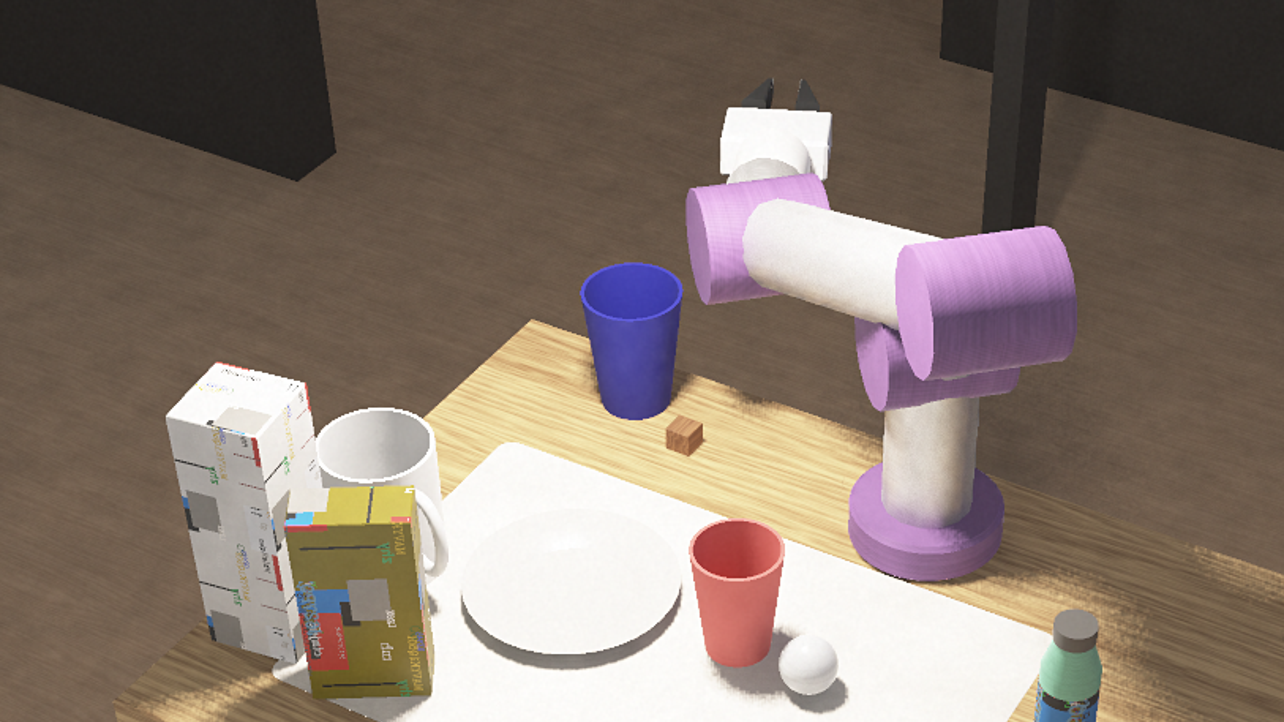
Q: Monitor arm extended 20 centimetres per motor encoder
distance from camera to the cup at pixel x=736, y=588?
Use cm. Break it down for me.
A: Physical size ≈ 10.8 cm
Endpoints: (736, 518), (736, 665)
Size in the image = 665 - 518 = 147 px
Focal length ≈ 2350 px
Distance = focal length · physical size / size in the image = 2350 · 10.8 / 147 = 172.7 cm
